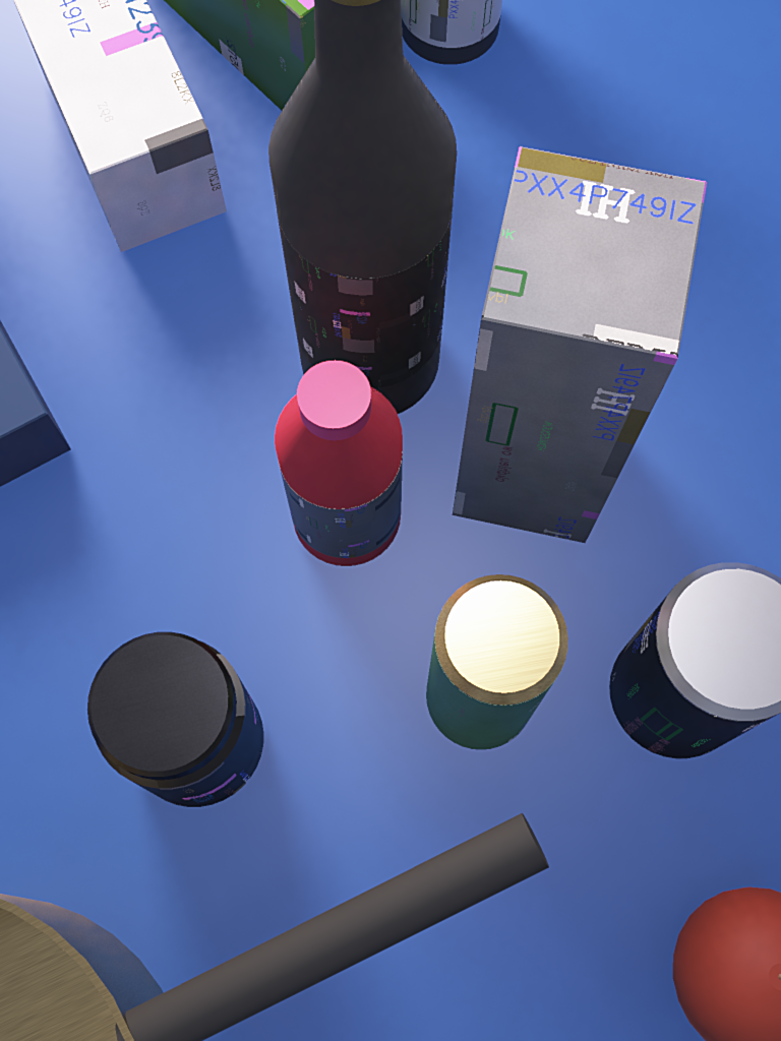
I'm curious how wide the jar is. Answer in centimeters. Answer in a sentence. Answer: Edge to edge, the jar spans 6.5cm.
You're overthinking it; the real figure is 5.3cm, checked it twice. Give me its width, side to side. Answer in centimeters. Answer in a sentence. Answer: The physical width of the jar comes out to 5.3cm.
